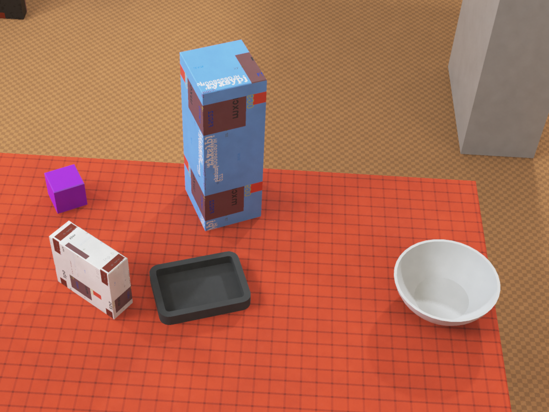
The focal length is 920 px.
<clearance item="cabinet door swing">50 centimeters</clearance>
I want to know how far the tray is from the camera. About 100.6 centimeters.
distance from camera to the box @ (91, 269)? About 93.7 centimeters.
